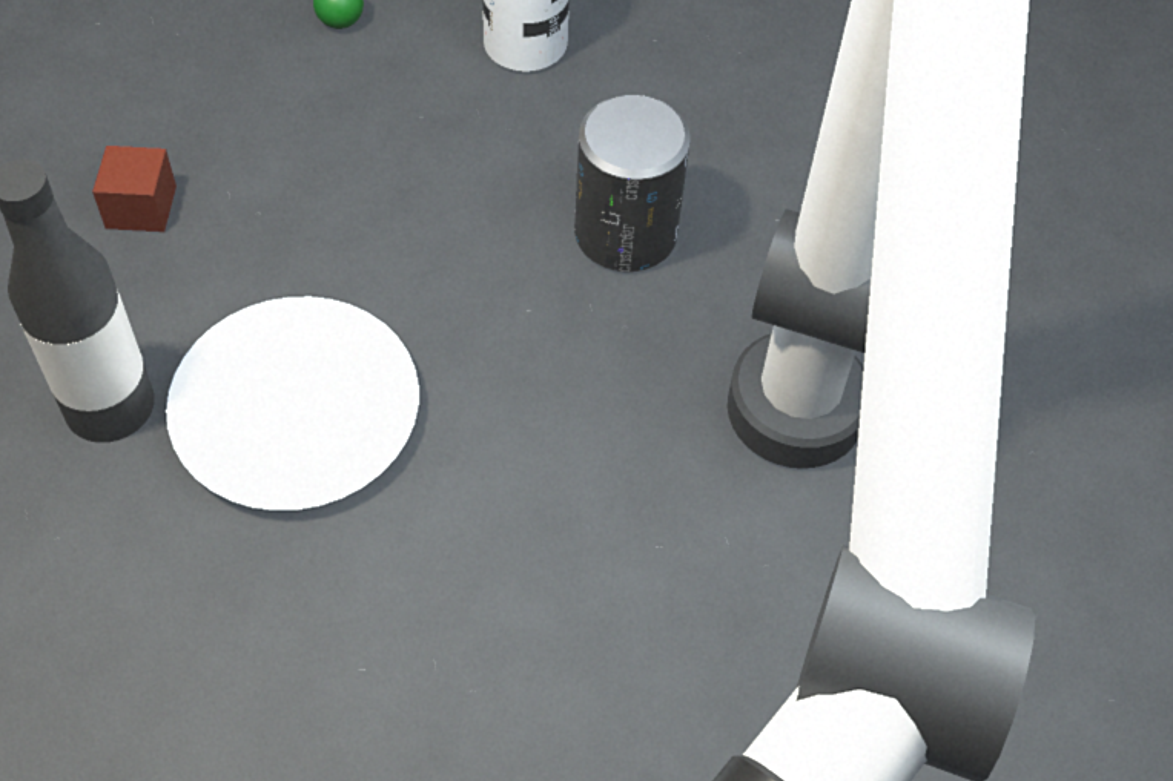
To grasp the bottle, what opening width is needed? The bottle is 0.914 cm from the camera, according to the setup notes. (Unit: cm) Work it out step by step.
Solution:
0.914 cm can't be right, so I'll go by the picture.
Distance from the camera ≈ 91.4 cm
Edge pixels: (20, 320), (113, 279)
Size in pixels = sqrt((113 - 20)^2 + (320 - 279)^2) = 102 px
Focal length ≈ 1560 px
Actual size = distance from the camera * size in pixels / focal length = 91.4 * 102 / 1560 = 6.0 cm
